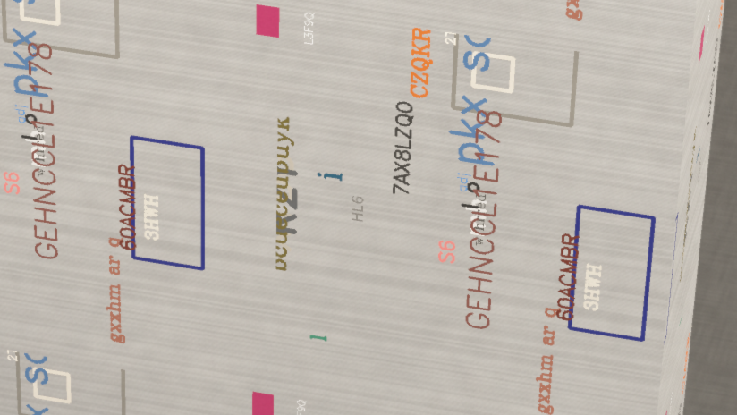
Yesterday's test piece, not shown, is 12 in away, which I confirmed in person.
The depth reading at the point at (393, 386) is 29.4 in.
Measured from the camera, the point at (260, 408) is 30 in away.
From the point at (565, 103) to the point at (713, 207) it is 11.3 in.
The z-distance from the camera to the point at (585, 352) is 28.7 in.
